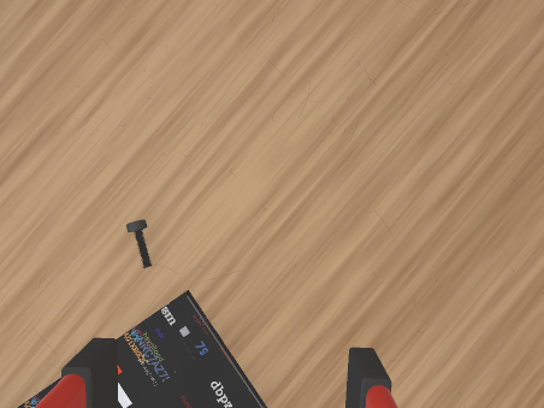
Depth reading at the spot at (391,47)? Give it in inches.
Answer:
8.4
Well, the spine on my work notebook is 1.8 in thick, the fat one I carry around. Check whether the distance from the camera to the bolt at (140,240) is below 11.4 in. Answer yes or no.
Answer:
Yes.
